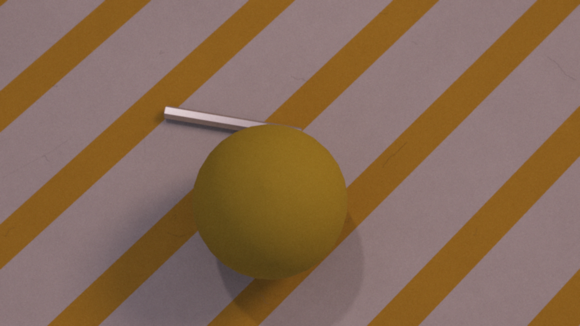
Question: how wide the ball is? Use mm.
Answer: around 44mm

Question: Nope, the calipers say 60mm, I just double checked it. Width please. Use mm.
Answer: 60mm

